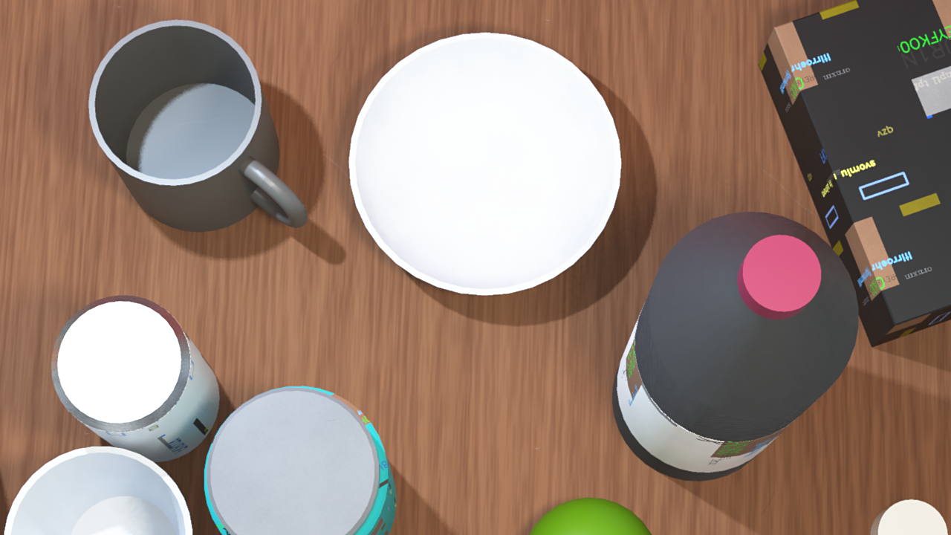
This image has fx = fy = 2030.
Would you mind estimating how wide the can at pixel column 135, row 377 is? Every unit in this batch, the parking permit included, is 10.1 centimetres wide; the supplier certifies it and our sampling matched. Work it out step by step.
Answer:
Depth ≈ 95.9 cm
Endpoints: (80, 421), (189, 339)
Size in the image = √((189 - 80)² + (421 - 339)²) = 136 px
Actual size = depth × size in the image / focal length = 95.9 × 136 / 2030 = 6.4 cm
